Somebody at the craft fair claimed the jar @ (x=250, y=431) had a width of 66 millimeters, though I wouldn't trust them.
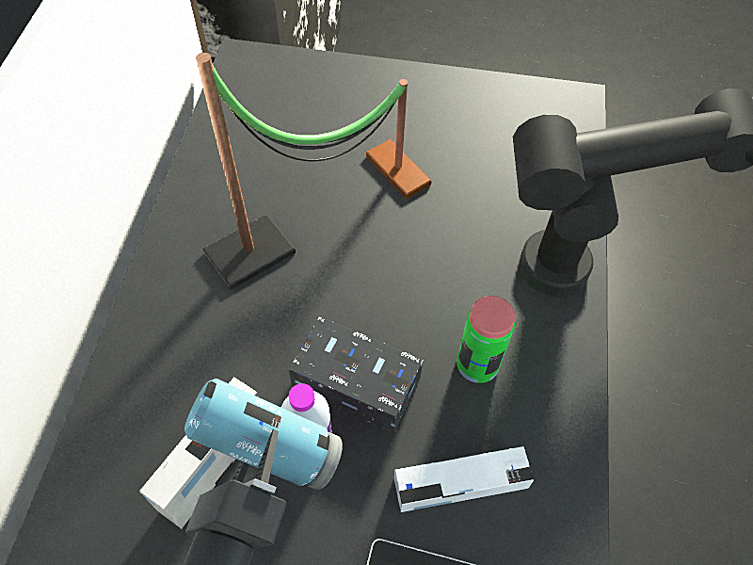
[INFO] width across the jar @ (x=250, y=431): 62 millimeters
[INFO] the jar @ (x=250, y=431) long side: 156 millimeters
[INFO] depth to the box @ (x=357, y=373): 980 millimeters
